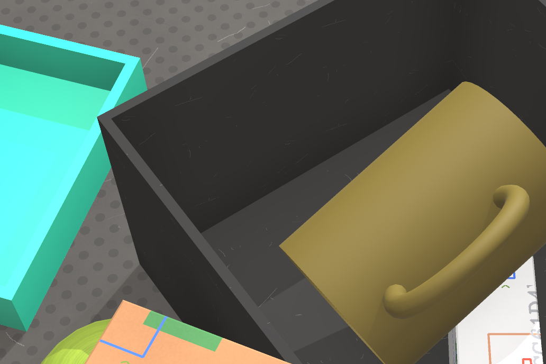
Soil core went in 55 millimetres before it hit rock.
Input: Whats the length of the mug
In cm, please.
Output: 11.1 centimetres
